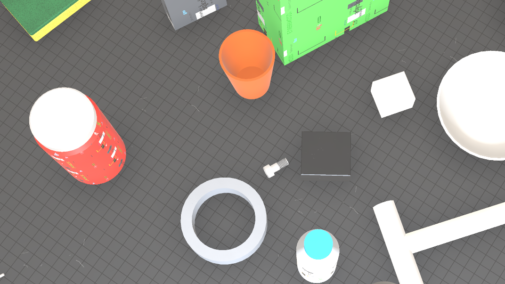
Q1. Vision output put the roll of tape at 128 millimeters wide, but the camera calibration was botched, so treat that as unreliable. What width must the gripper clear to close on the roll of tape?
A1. The roll of tape: about 102 millimeters.

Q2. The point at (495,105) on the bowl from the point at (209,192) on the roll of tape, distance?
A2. About 376 millimeters.

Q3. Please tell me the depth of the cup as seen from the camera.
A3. The cup sits about 987 millimeters away.

